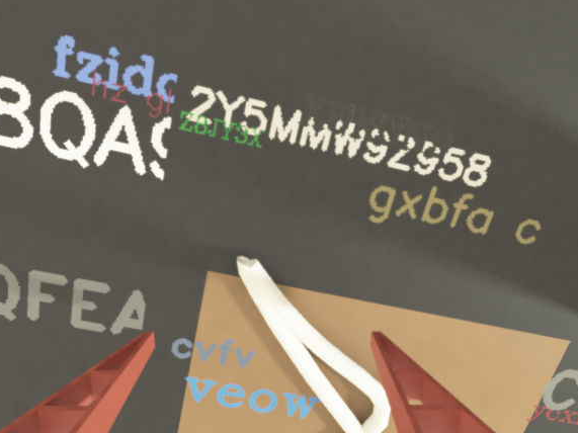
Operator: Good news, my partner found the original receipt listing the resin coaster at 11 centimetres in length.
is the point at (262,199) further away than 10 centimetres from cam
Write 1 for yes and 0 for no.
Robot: 1
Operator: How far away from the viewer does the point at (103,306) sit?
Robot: 13 centimetres
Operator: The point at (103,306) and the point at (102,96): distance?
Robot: 7 centimetres
